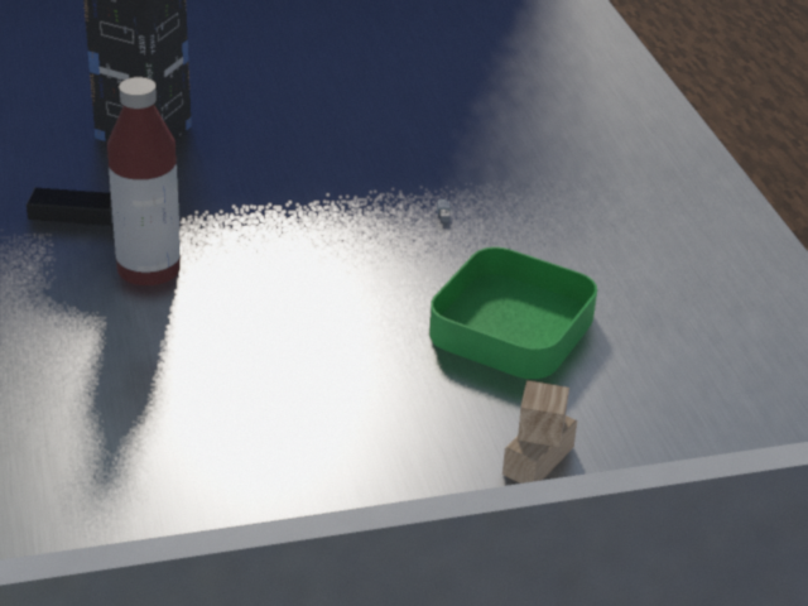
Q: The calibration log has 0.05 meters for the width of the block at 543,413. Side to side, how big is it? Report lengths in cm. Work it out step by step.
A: Actual size = 5.0 cm (given)
So the width is 5.0 cm.
